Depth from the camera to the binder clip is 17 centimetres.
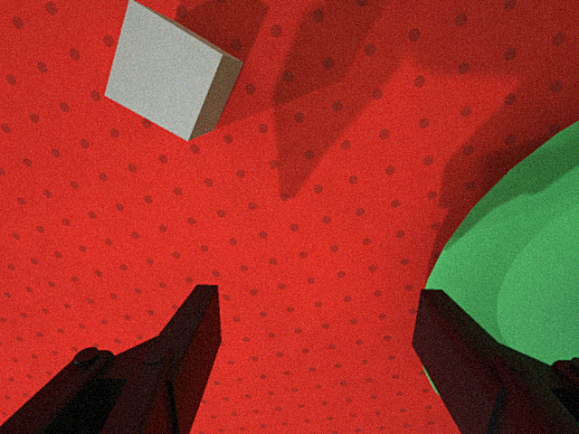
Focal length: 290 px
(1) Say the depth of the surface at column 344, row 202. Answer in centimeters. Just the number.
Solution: 14.7
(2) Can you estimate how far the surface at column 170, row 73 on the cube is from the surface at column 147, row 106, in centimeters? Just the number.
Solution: 1.4
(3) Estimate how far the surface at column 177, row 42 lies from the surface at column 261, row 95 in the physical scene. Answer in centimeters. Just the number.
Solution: 4.2
